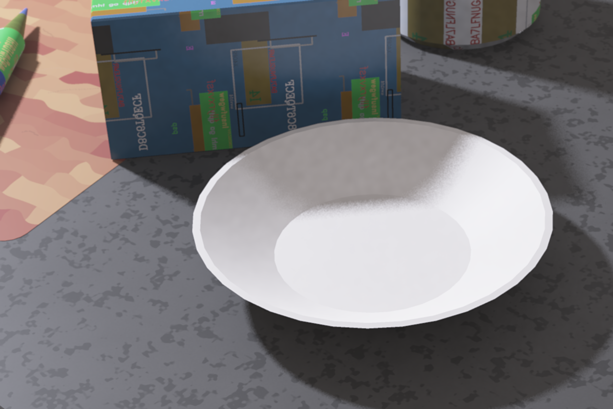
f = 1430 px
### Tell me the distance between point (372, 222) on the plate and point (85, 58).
21.4 cm

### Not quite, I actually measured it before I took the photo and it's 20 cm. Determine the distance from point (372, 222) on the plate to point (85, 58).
20 cm

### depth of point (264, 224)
55.7 cm

